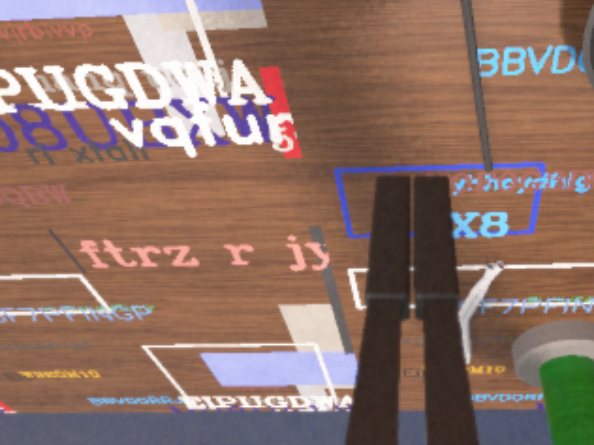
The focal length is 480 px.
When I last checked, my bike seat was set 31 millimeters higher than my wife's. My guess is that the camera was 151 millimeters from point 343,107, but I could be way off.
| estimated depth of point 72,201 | 355 millimeters |
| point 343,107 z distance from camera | 253 millimeters |
